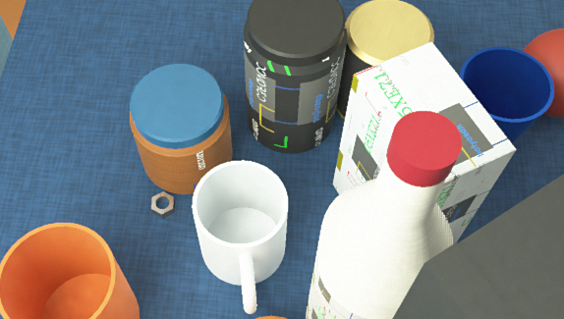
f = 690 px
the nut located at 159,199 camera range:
0.614 m.
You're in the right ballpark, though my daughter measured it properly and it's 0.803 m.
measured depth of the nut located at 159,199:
0.803 m.
